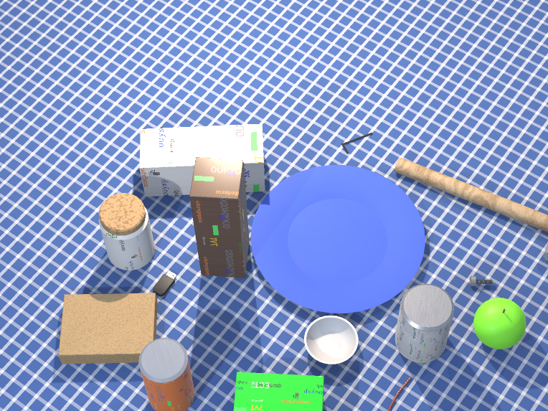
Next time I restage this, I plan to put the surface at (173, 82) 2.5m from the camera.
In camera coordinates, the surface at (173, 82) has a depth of 1.9m.
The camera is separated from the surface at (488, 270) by 1.7m.
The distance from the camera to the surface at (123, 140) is 1.8m.
